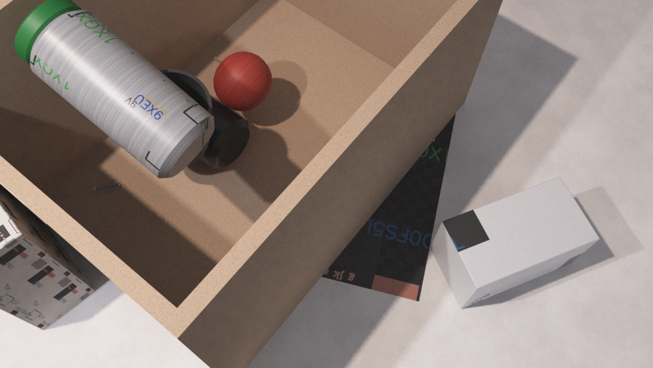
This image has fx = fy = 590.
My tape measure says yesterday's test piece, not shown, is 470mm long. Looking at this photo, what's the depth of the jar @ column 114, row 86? 434mm
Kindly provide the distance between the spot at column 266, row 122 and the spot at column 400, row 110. 239mm
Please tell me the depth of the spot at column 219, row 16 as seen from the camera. 700mm
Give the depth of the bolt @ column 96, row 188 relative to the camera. 628mm
